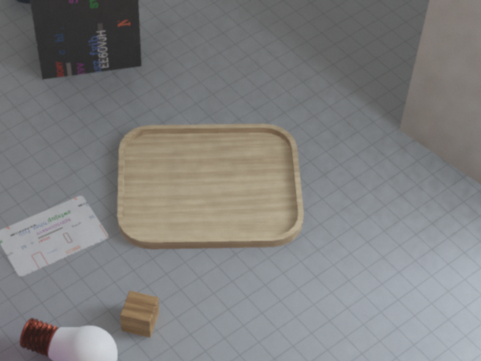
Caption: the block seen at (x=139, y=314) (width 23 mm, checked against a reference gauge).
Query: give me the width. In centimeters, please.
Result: The stated value is 2.3 cm.
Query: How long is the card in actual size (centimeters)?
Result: 6.8 cm end to end.
